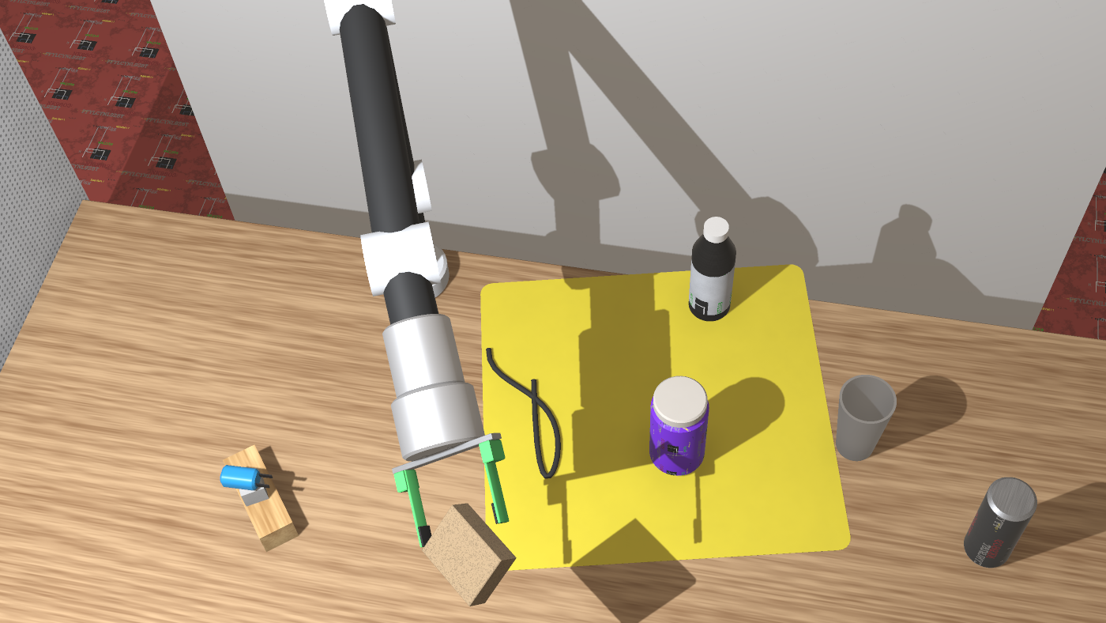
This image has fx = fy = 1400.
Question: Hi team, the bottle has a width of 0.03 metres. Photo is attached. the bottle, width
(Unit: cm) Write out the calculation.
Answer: Real size = 3.0 cm (your figure)
So the width is 3.0 cm.
